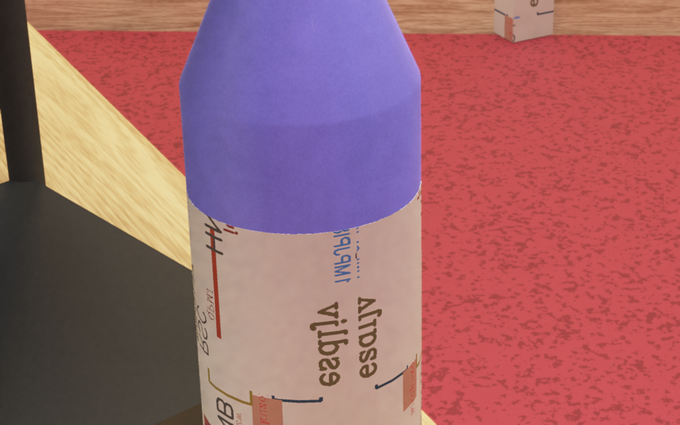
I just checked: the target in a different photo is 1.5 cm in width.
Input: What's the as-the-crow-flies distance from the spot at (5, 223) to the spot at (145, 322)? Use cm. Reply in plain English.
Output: Estimated: 13.2 cm.
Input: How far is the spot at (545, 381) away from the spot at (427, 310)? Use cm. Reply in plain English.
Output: It's about 22.2 cm.
